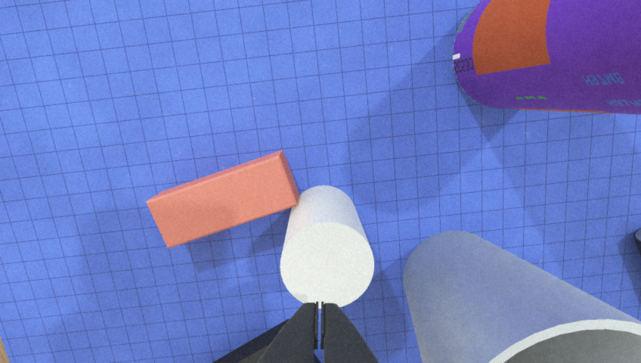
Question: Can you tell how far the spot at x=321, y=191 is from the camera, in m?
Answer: 0.173 m

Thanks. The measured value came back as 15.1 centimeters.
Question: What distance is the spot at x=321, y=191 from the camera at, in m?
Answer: 0.151 m

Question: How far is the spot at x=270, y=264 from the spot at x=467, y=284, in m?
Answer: 0.09 m

